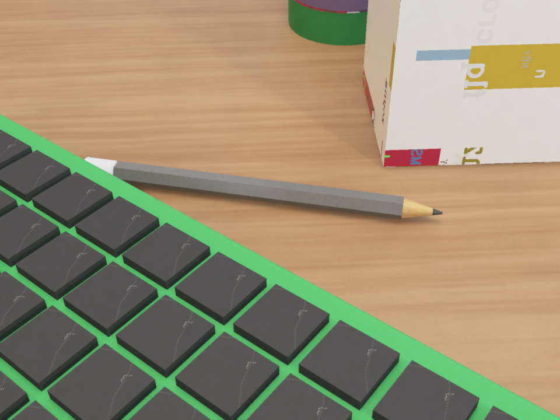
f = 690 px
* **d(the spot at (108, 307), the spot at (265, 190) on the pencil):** 70 mm
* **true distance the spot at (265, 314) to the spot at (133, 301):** 32 mm
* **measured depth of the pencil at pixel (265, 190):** 216 mm
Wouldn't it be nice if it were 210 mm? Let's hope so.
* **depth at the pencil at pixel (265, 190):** 216 mm
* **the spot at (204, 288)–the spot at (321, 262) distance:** 43 mm
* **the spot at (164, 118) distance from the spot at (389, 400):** 153 mm
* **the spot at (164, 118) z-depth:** 260 mm
